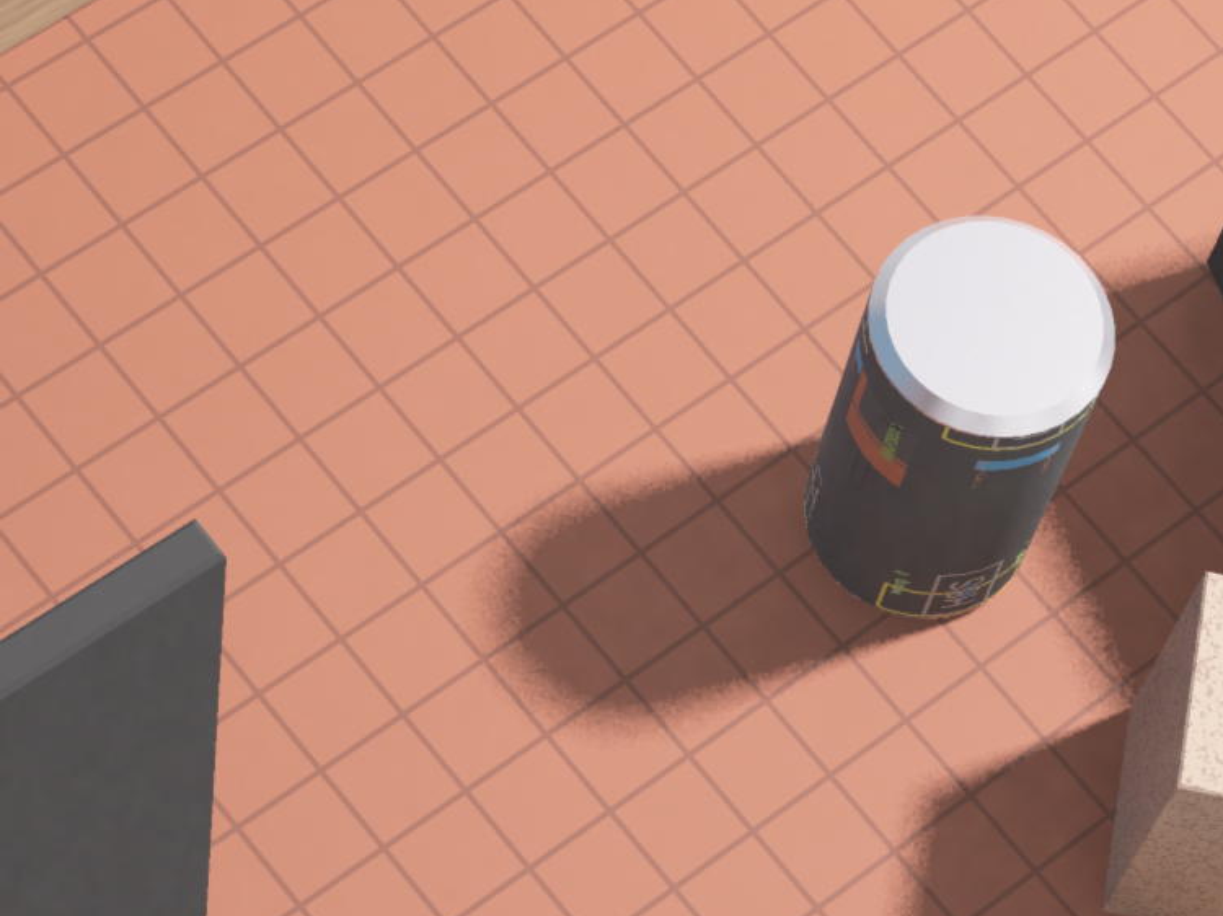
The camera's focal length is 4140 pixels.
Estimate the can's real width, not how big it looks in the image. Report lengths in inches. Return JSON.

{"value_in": 2.5}

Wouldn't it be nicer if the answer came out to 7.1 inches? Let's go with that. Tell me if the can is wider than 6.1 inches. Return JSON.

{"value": false}

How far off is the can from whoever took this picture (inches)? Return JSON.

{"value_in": 42.1}

